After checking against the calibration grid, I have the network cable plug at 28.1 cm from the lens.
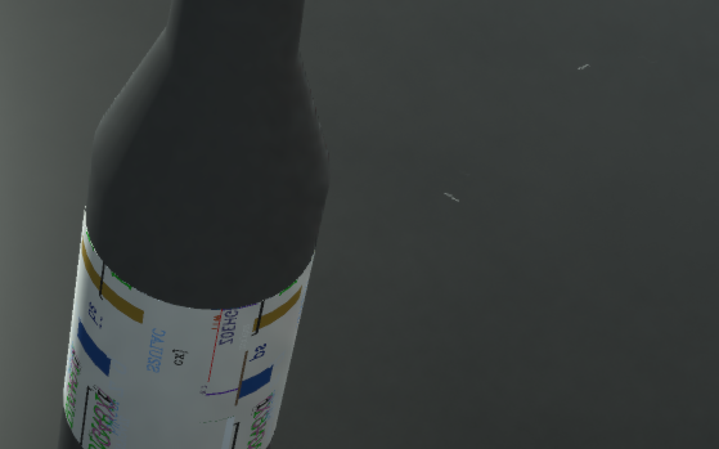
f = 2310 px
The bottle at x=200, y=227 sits 55.3 cm from the camera.
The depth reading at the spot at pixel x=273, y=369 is 60.7 cm.
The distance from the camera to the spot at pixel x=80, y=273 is 59.7 cm.
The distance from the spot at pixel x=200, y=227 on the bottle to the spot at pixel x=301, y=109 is 3.7 cm.
